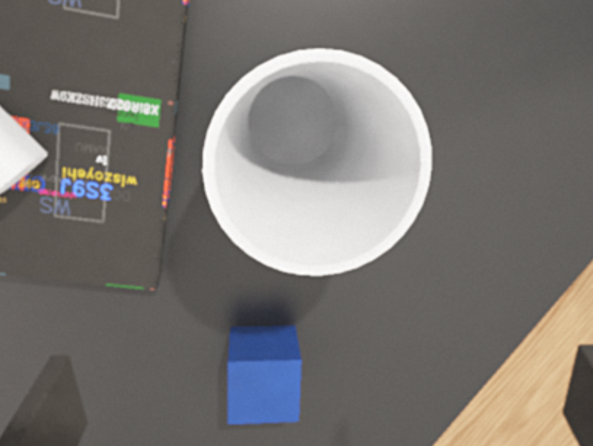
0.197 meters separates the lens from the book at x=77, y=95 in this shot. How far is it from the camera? 0.197 meters.
